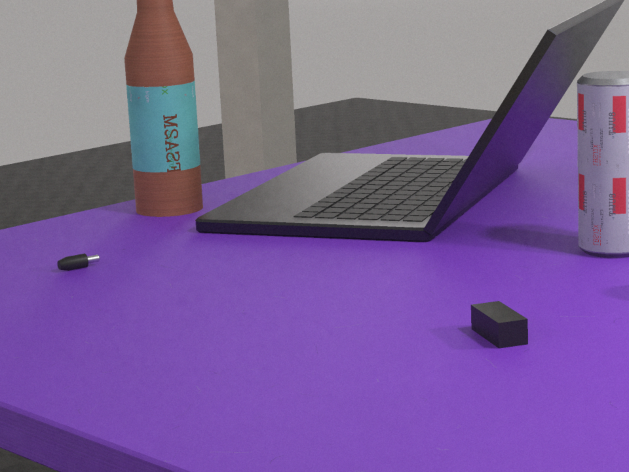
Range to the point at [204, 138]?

about 254.7in

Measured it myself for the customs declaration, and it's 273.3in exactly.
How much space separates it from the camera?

273.3in

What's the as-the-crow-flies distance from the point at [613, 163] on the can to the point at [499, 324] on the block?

about 9.9in

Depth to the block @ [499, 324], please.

about 39.2in

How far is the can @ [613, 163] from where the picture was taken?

about 46.8in

